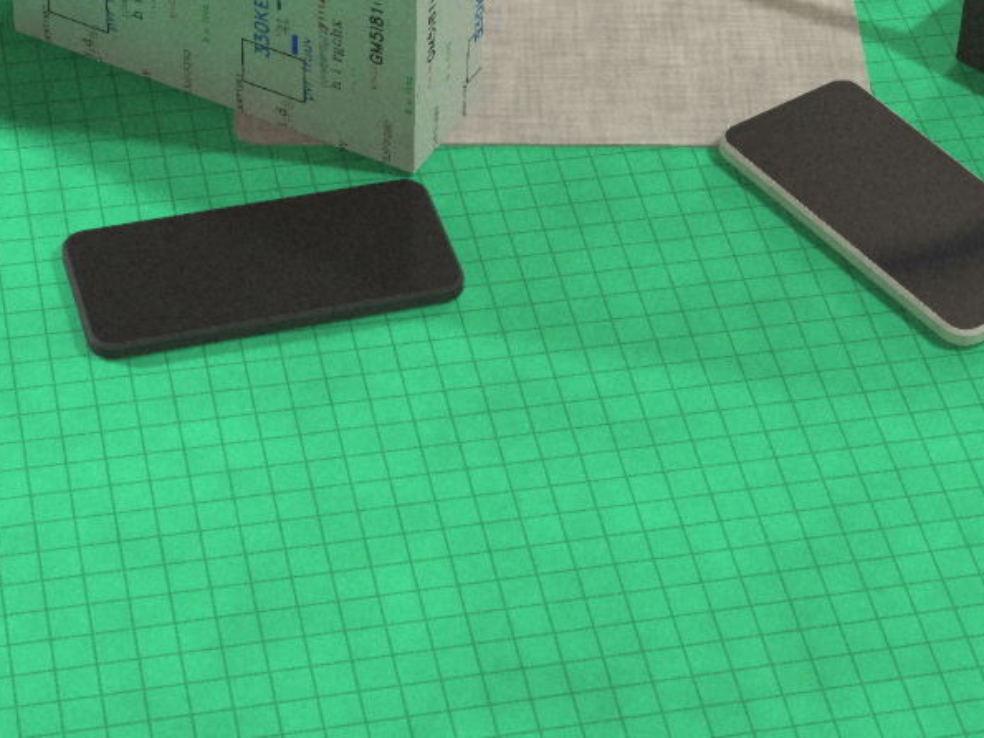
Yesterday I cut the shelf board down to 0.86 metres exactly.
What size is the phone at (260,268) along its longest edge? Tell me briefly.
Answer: About 0.15 metres, I think.
